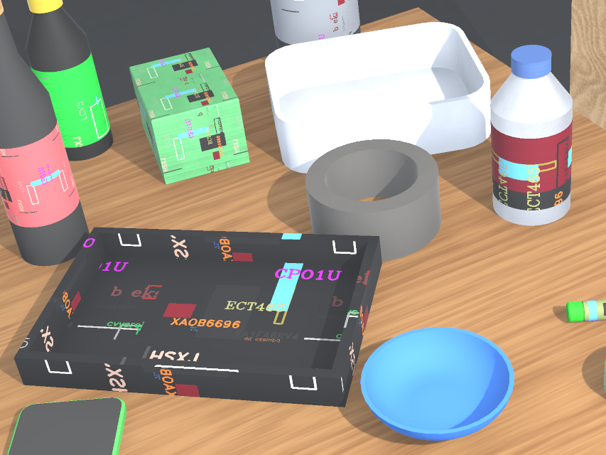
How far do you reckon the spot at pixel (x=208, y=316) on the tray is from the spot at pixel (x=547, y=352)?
roughly 253 mm

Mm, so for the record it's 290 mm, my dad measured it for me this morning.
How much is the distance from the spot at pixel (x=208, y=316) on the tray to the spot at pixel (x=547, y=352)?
290 mm

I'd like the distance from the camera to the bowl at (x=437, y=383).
roughly 860 mm

